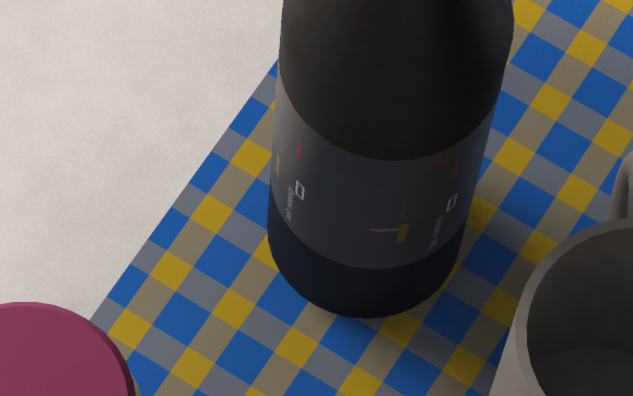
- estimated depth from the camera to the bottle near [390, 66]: 63.2 cm
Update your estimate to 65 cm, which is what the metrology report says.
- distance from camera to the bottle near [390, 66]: 65 cm
